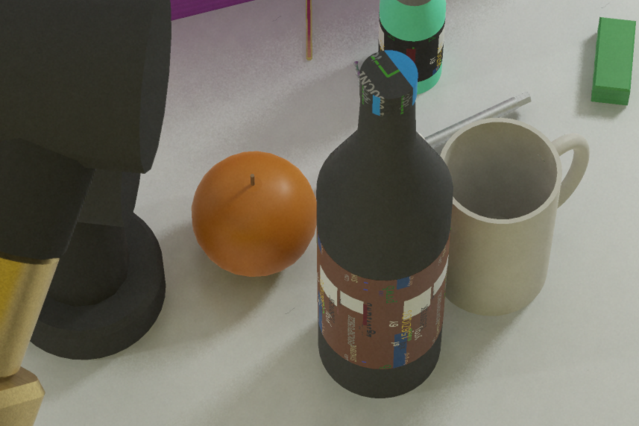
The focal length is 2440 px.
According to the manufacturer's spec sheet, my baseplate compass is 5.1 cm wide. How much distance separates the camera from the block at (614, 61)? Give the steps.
True size ≈ 2.4 cm
Endpoints: (595, 59), (632, 63)
Size in the image = sqrt((632 - 595)^2 + (63 - 59)^2) = 37 px
Distance from the camera = focal length * true size / size in the image = 2440 * 2.4 / 37 = 158.3 cm
